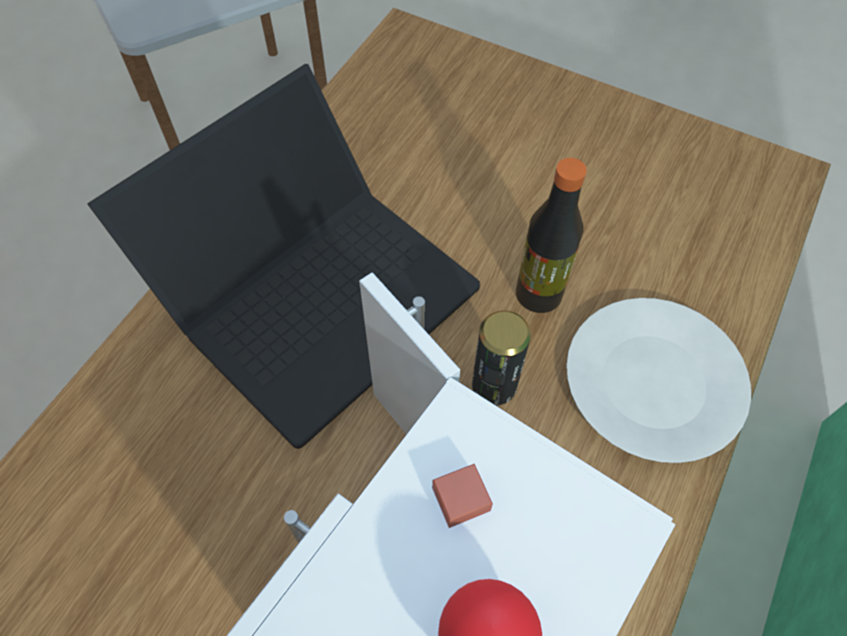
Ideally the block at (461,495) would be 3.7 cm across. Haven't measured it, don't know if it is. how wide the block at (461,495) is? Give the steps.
Depth ≈ 52.7 cm
Endpoints: (439, 504), (484, 486)
Apparent span = √((484 - 439)² + (504 - 486)²) = 48 px
Focal length ≈ 730 px
Real span = depth × apparent span / focal length = 52.7 × 48 / 730 = 3.5 cm
